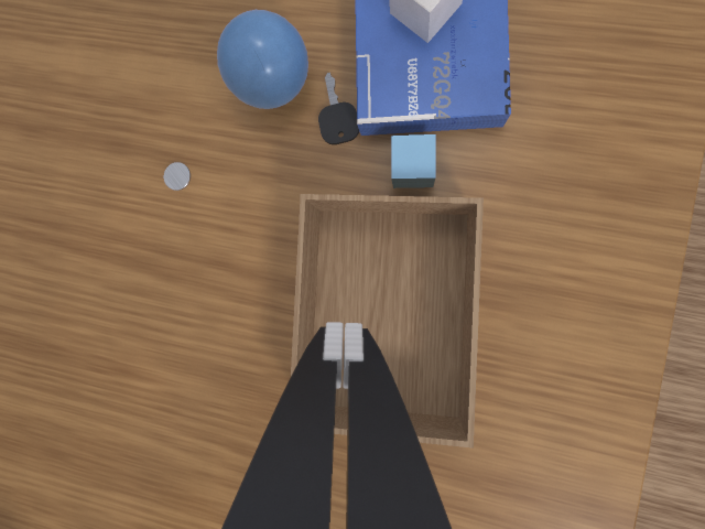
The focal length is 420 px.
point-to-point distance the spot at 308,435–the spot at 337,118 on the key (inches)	9.2
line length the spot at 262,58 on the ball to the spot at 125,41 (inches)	5.8
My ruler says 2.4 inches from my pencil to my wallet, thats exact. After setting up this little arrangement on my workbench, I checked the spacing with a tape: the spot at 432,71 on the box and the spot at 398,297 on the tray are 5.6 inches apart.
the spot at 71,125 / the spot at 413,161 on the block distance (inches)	10.3
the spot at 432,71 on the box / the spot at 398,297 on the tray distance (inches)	5.6
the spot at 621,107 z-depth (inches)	10.5
